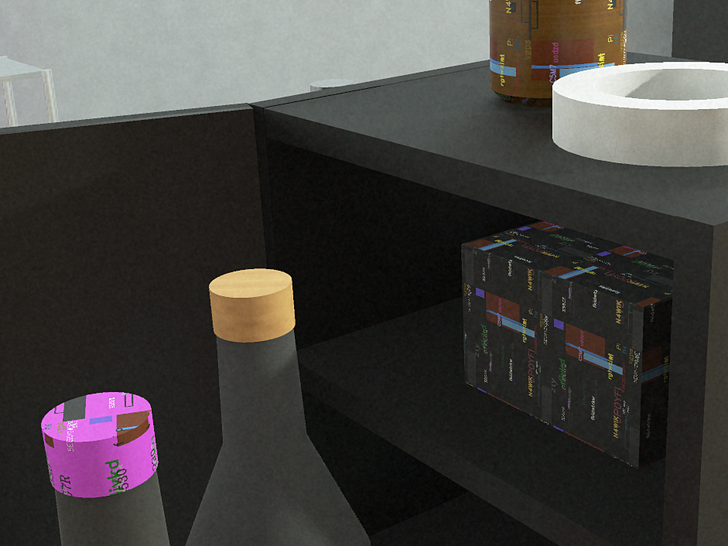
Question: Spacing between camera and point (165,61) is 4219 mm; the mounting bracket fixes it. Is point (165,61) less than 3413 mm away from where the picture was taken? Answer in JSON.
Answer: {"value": false}

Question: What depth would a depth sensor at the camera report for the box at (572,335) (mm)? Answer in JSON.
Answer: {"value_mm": 751}

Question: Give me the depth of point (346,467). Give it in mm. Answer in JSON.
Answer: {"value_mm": 1008}

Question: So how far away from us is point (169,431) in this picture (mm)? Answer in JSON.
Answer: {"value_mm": 944}

